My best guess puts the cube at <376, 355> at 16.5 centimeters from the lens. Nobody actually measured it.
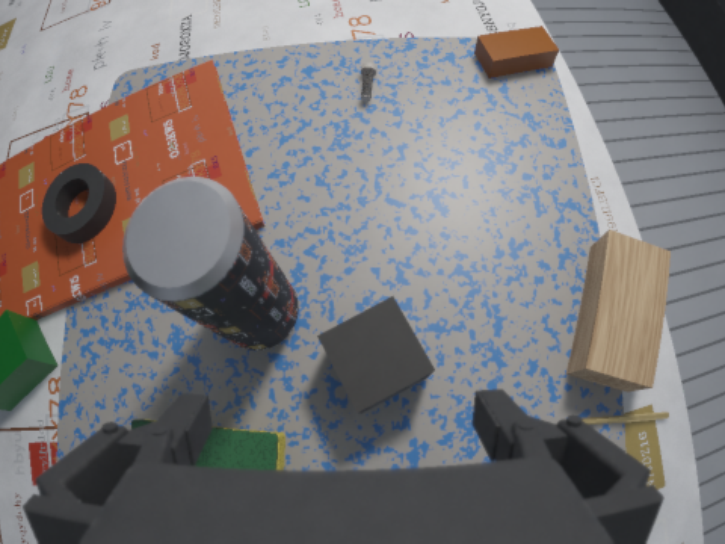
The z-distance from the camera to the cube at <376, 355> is 24.5 centimeters.
